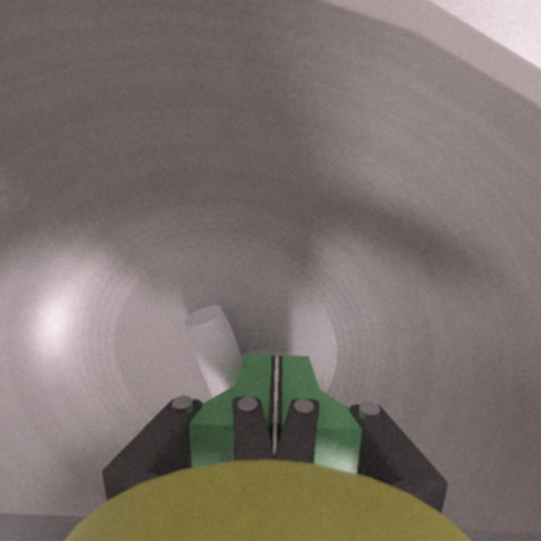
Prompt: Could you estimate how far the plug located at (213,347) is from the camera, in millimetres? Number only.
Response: 114

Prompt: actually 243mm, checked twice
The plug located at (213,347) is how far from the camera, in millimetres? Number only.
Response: 243

